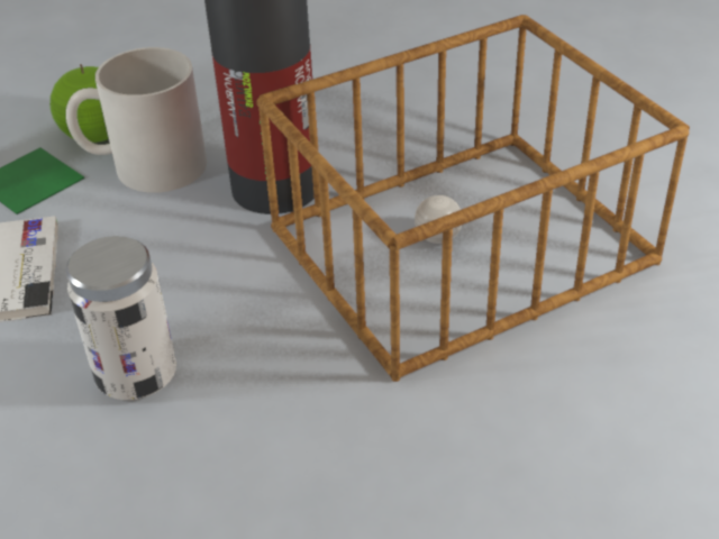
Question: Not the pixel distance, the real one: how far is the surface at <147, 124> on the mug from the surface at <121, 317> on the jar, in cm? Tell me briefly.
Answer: I get 27.7 cm.

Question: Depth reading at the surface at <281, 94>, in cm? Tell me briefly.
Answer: Looks like 88.1 cm.

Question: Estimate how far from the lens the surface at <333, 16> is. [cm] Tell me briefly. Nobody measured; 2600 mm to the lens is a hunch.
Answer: Roughly 129 cm from the viewpoint.

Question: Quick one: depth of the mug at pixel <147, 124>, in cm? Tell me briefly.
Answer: 97.2 cm from the camera.

